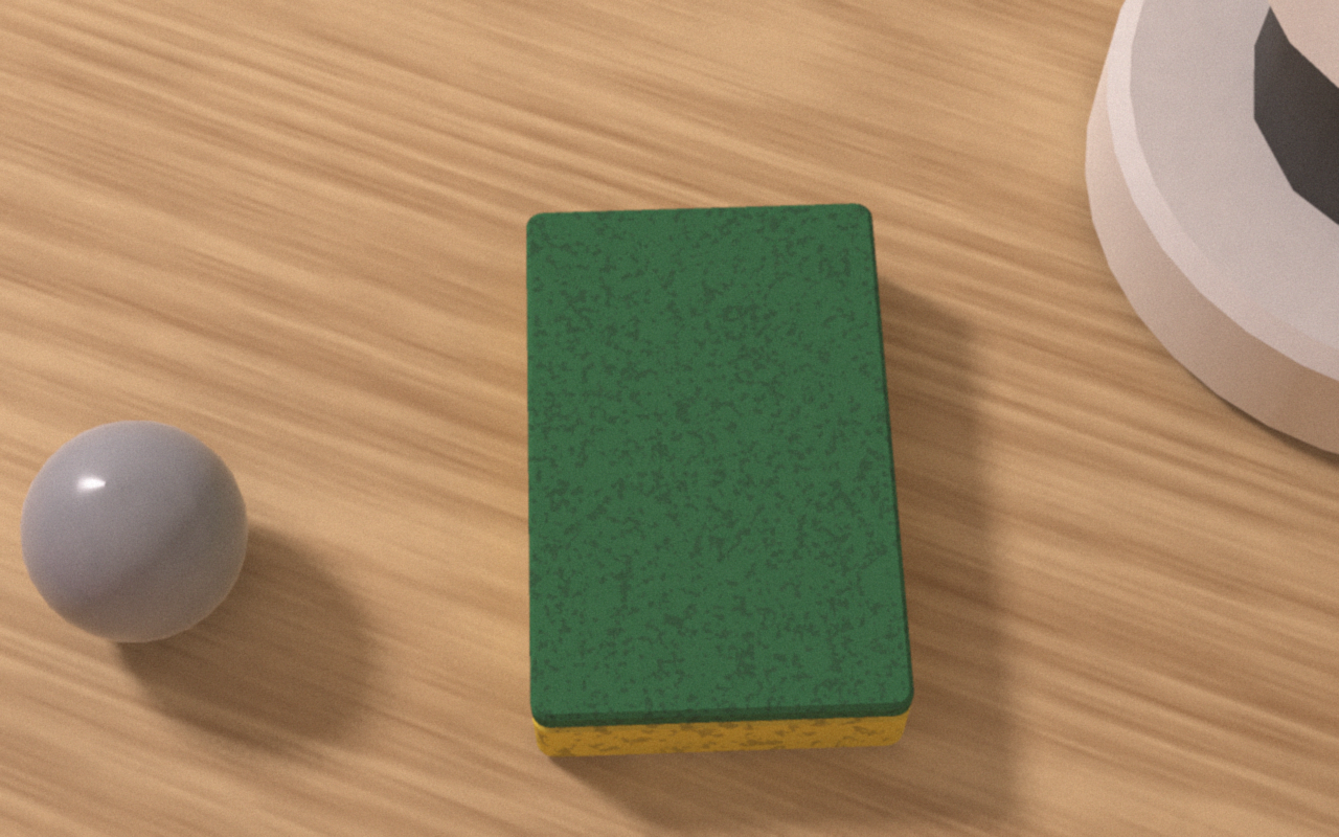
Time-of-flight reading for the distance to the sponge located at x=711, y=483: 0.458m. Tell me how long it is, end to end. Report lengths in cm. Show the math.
Distance from the camera = 45.8 cm (as stated)
Opposite edges: (705, 208), (724, 750)
Apparent size = sqrt((724 - 705)^2 + (750 - 208)^2) = 542 px
Focal length ≈ 2250 px
Real size = distance from the camera * apparent size / focal length = 45.8 * 542 / 2250 = 11.0 cm
